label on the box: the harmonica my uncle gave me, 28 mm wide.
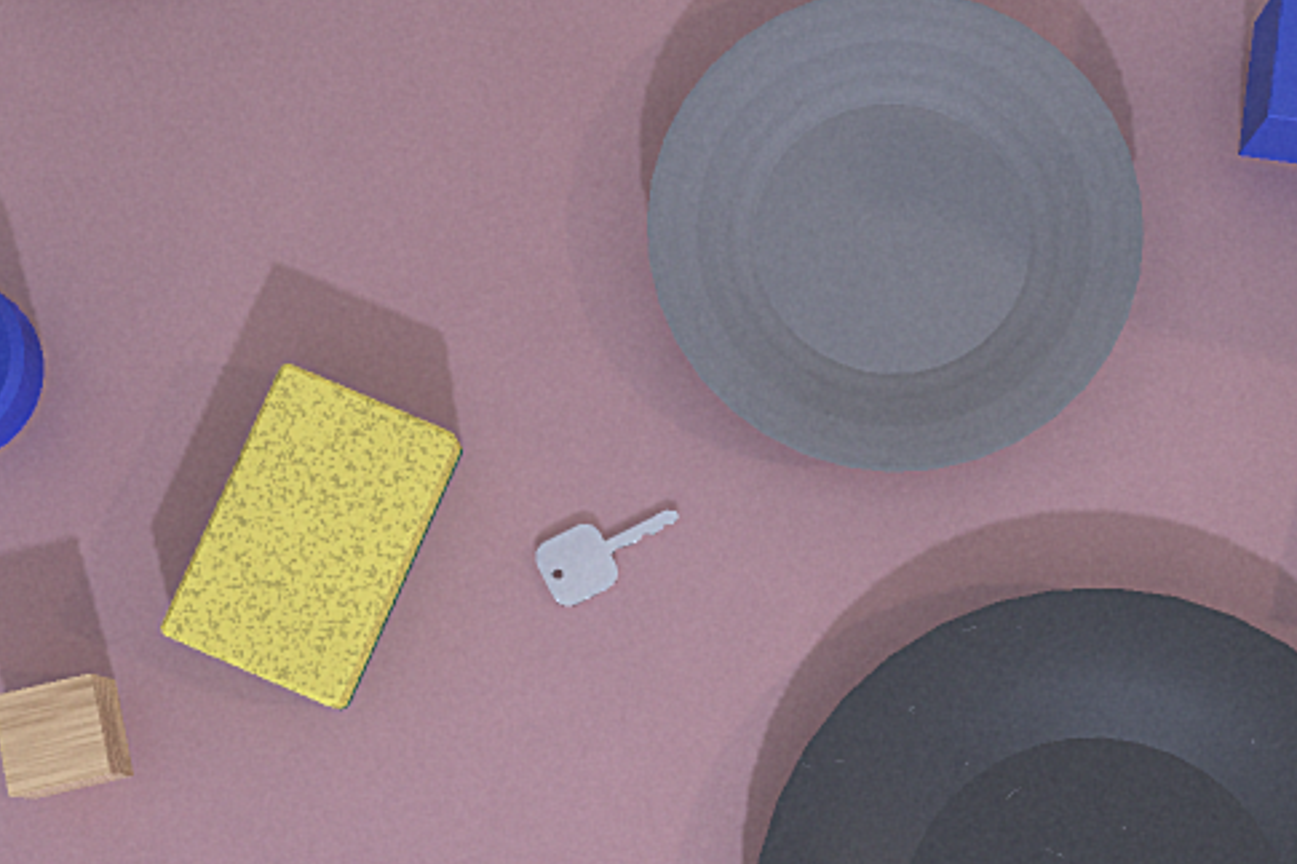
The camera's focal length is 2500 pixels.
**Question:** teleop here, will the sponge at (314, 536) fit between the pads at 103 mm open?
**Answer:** Yes

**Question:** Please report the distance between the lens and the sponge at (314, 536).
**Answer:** ~910 mm

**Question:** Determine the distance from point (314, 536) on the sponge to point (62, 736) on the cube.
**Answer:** ~113 mm

